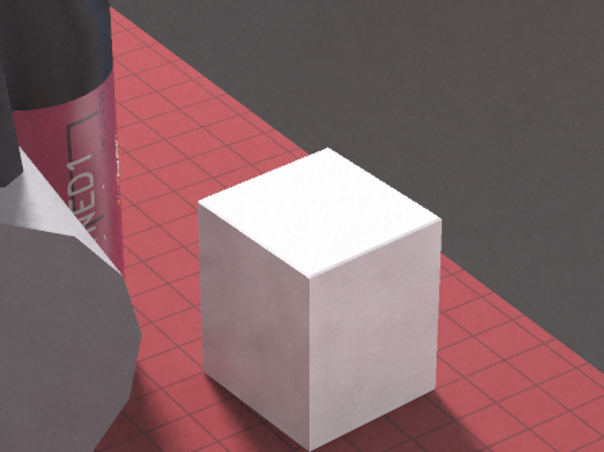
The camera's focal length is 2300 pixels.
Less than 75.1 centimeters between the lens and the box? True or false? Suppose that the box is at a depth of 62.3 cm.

True.

